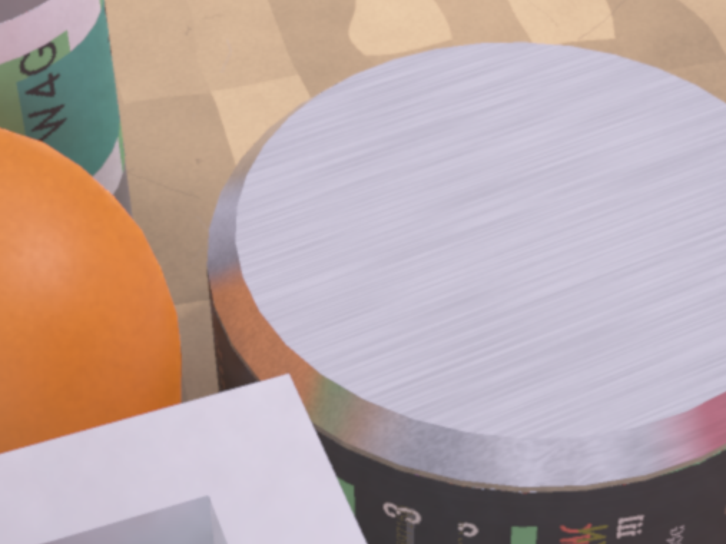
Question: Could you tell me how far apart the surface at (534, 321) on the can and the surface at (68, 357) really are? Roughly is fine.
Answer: Approximately 6 centimetres

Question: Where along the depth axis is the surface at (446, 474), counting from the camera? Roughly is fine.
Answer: Approximately 22 centimetres

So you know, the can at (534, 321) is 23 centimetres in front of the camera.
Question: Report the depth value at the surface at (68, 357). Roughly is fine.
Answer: Approximately 21 centimetres

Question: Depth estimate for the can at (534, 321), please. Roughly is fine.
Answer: 23 centimetres

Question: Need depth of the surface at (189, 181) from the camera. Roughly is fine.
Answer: Approximately 30 centimetres

